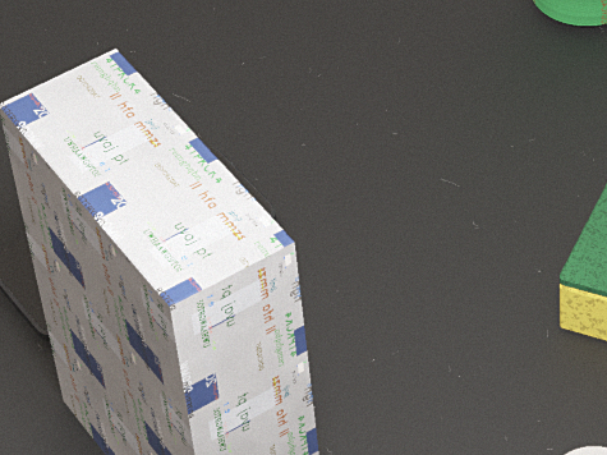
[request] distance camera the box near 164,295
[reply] 1079 millimeters, roughly.
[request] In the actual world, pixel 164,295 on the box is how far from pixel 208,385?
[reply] ~60 millimeters
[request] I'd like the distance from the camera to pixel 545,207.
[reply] Its depth is about 1383 millimeters.
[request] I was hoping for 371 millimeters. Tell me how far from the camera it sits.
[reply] 1383 millimeters from the camera.
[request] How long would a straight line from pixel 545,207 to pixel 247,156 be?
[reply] Roughly 167 millimeters in a straight line.
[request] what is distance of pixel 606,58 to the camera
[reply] It's roughly 1459 millimeters from the lens.
